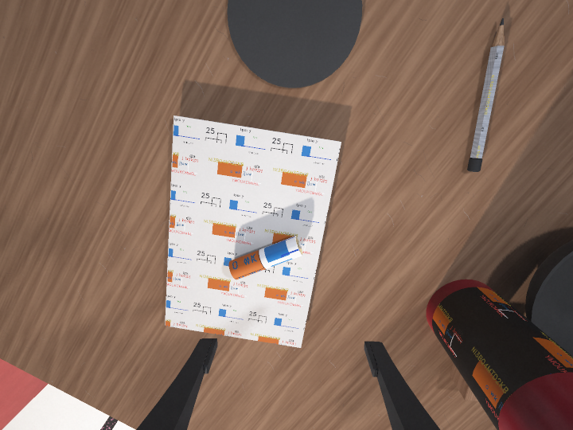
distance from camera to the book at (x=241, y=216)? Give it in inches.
10.5 in
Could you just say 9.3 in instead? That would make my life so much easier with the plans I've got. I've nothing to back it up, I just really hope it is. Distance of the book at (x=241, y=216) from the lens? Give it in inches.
10.5 in
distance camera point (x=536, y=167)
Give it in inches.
10 in
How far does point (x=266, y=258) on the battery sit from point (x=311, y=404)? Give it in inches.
7.9 in
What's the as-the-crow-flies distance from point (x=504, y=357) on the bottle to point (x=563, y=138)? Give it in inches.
7.4 in
